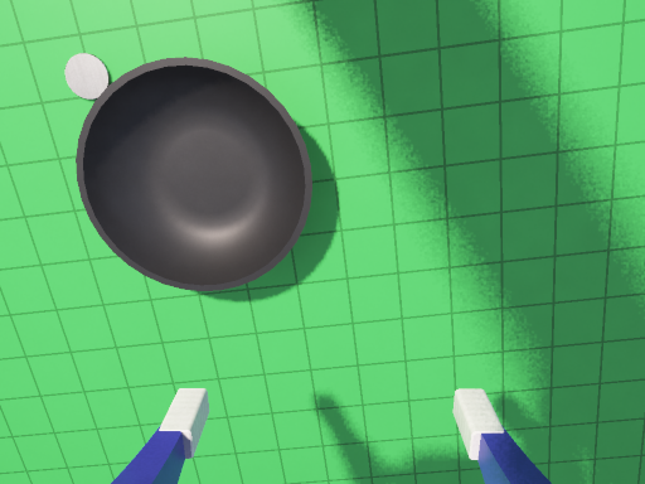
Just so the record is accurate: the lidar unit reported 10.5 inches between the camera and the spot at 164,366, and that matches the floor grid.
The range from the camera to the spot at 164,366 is 10.5 inches.
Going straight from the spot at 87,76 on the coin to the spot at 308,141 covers 4 inches.
